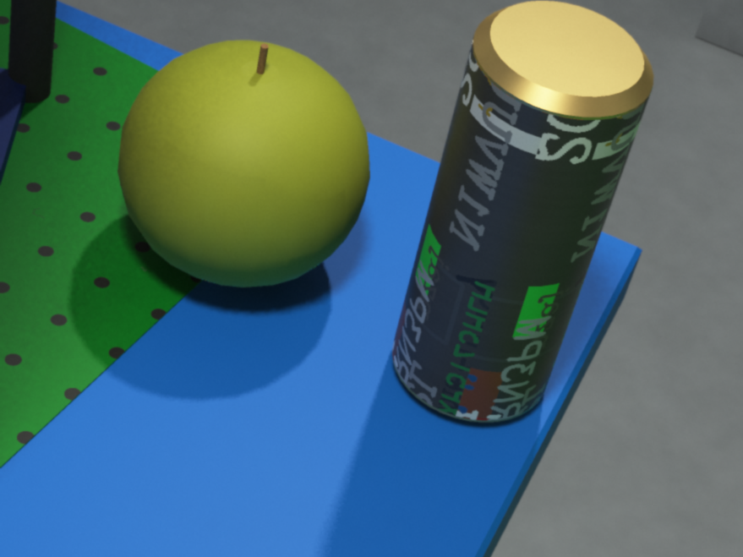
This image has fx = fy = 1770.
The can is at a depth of 50.7 centimeters.
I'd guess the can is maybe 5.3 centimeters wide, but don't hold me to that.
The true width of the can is 5.1 centimeters.
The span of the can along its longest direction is 13.8 centimeters.
